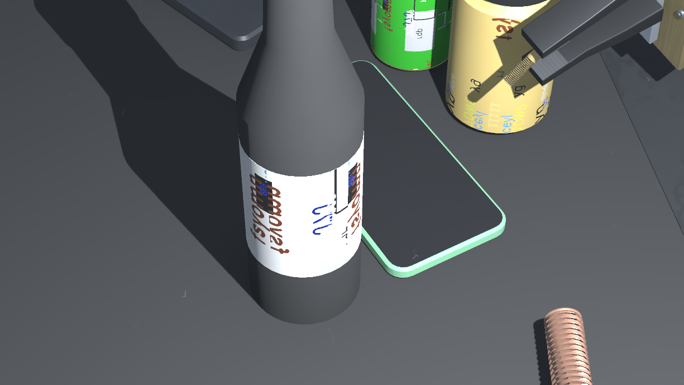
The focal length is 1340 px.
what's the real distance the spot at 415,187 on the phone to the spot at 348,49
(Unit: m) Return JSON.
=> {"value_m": 0.132}
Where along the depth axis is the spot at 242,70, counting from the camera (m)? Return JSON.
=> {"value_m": 0.838}
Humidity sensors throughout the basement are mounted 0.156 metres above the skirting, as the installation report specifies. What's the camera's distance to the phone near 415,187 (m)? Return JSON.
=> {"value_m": 0.761}
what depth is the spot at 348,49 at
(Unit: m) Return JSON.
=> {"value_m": 0.851}
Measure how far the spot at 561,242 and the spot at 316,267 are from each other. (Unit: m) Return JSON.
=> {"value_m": 0.154}
